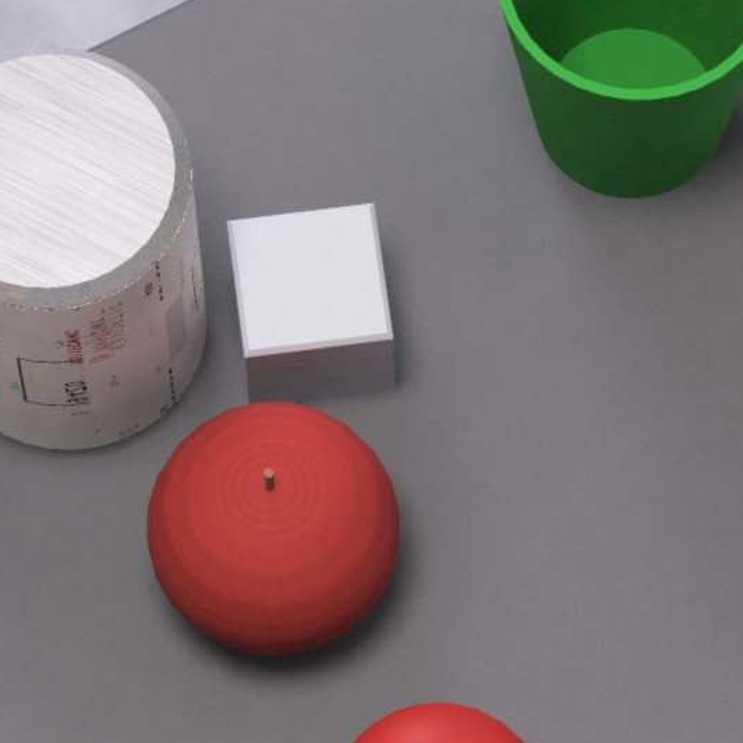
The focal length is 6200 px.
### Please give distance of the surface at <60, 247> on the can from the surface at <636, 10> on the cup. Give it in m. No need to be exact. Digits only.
0.2

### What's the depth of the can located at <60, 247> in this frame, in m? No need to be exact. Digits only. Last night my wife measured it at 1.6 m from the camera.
1.6

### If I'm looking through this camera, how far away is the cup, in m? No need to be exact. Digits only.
1.7

